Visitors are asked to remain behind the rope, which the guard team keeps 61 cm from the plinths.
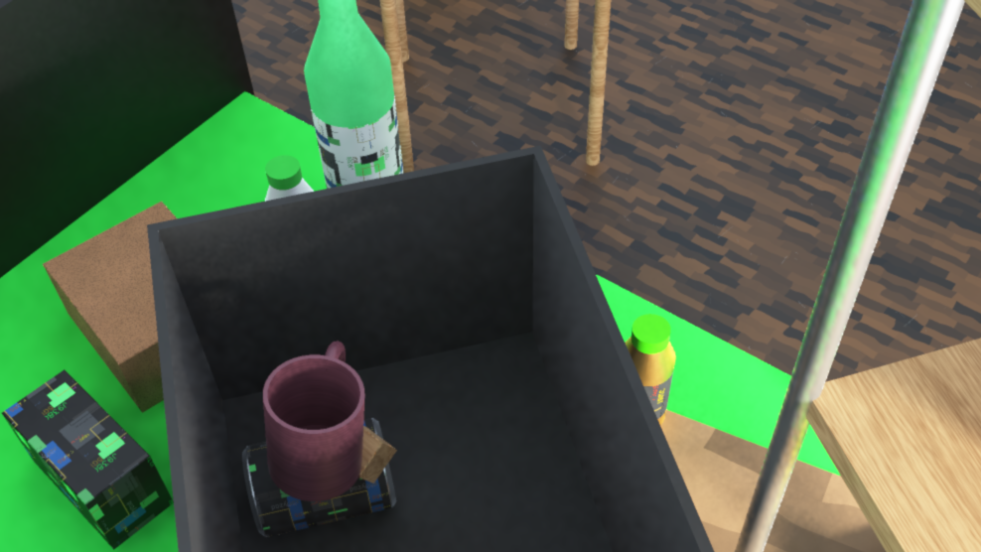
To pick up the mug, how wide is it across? Approx. 6.4 cm.
